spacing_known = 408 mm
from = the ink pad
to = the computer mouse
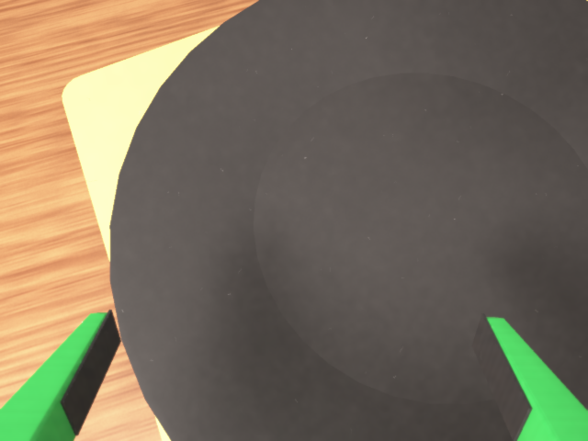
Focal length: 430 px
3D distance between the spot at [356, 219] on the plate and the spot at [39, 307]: 139 mm.
